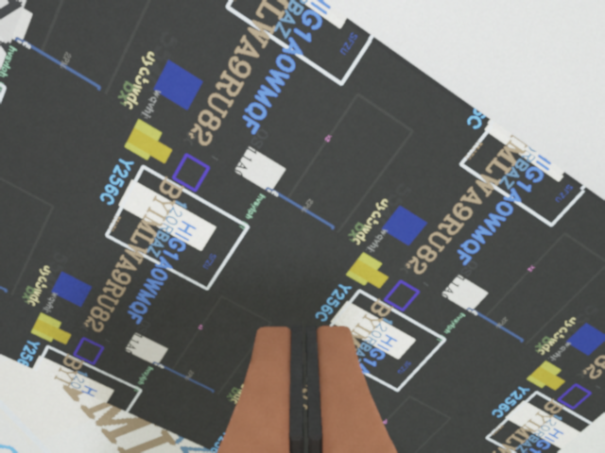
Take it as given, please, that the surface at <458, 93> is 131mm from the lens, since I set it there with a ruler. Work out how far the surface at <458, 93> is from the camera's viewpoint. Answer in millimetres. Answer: That's 131mm.
